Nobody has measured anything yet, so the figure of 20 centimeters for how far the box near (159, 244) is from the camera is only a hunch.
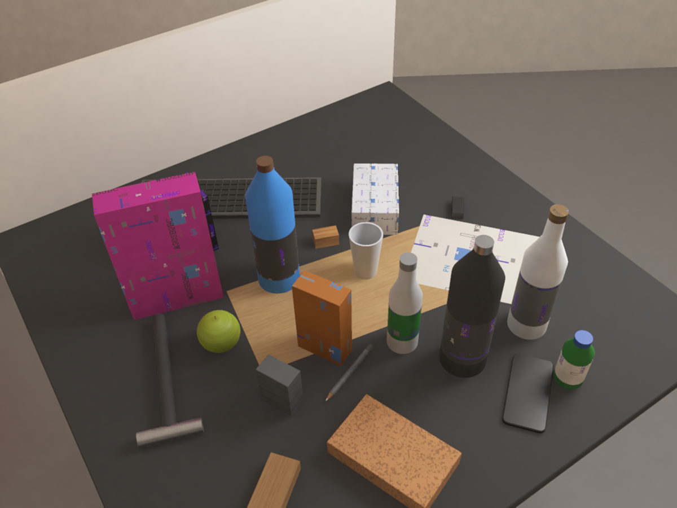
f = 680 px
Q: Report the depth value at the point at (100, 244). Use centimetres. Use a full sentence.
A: The distance from the camera to the point at (100, 244) is 151.9 centimeters.
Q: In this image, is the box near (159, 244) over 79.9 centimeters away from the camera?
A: Yes
